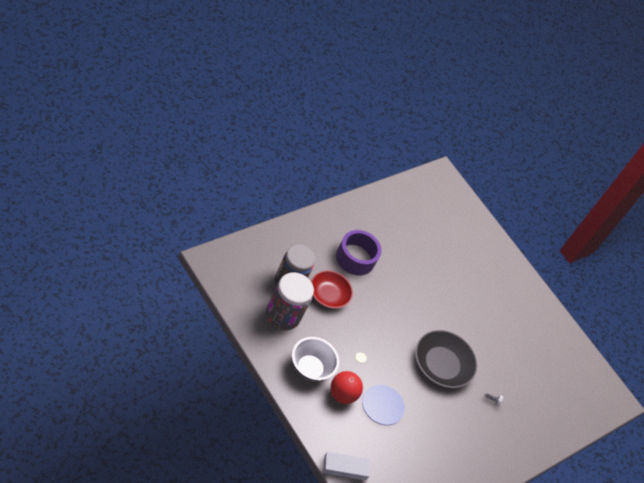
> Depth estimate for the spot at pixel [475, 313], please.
8.4 feet.
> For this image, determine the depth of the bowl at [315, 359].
7.8 feet.
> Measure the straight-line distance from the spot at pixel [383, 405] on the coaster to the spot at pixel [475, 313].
1.2 feet.
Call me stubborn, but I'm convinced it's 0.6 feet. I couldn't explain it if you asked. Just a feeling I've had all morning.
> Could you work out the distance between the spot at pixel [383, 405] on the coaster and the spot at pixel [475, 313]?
1.2 feet.
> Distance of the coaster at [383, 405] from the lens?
7.7 feet.
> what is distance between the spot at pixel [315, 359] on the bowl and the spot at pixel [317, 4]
7.4 feet.
